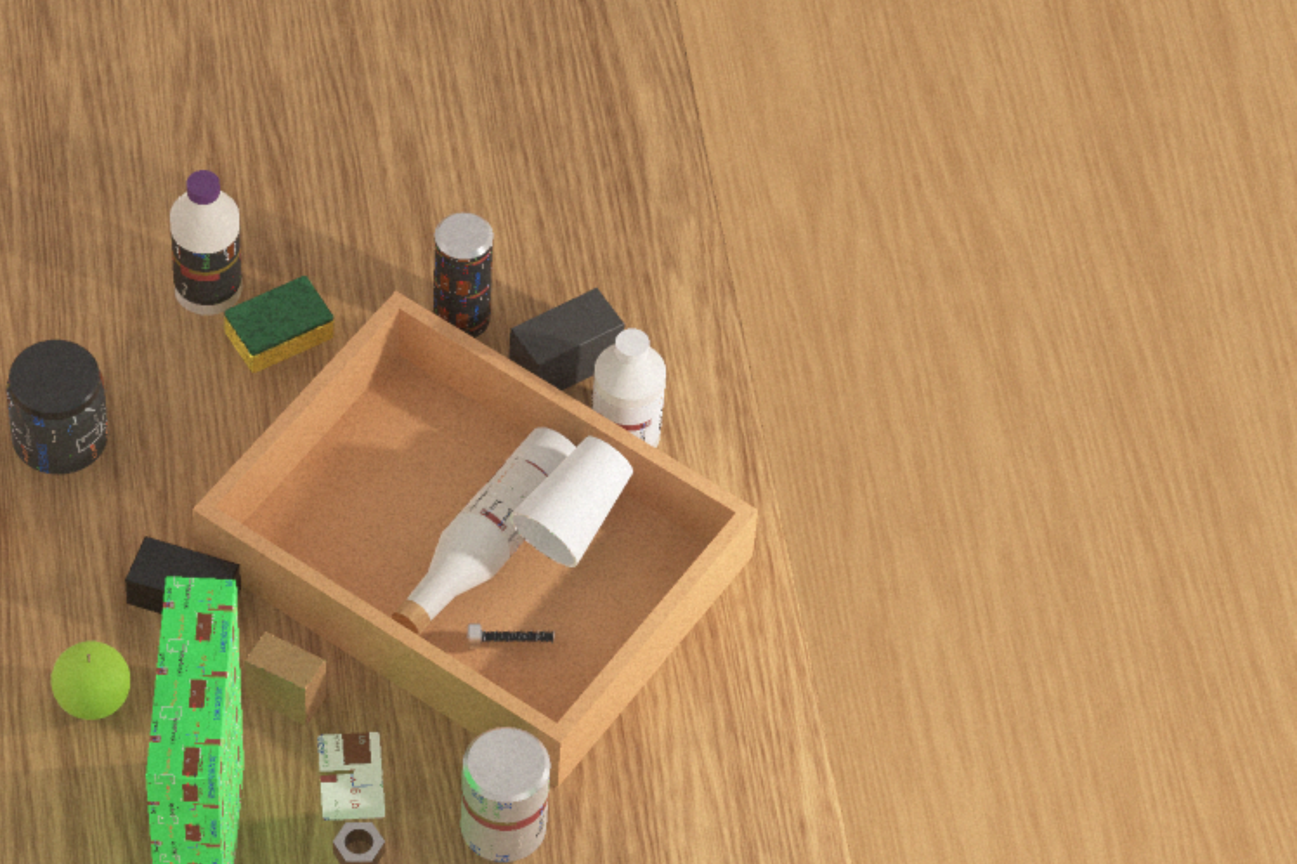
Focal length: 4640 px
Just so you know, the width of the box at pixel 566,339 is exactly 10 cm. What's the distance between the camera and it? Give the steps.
Real span = 10.0 cm, as given
Opposite edges: (523, 366), (619, 318)
Span in the image = sqrt((619 - 523)^2 + (366 - 318)^2) = 107 px
Depth = focal length * real span / span in the image = 4640 * 10.0 / 107 = 433.6 cm
